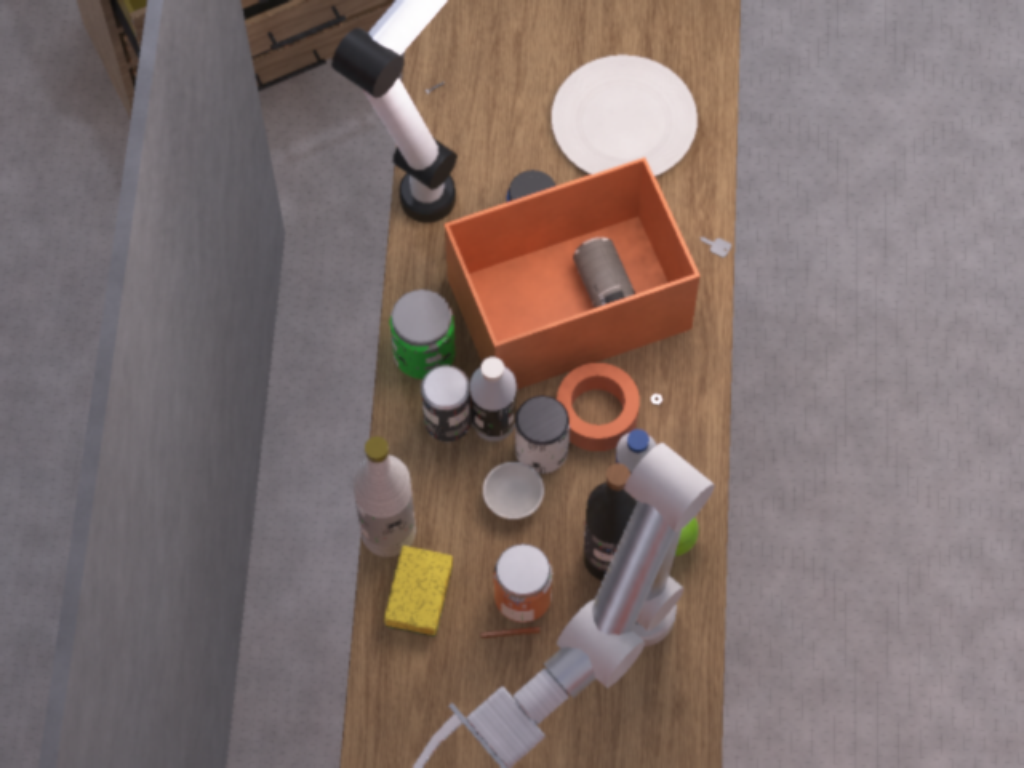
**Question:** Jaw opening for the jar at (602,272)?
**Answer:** 0.2 feet

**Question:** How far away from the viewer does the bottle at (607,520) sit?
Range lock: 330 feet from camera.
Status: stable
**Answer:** That 330 feet doesn't fit this picture. I'd estimate 10.3 feet.

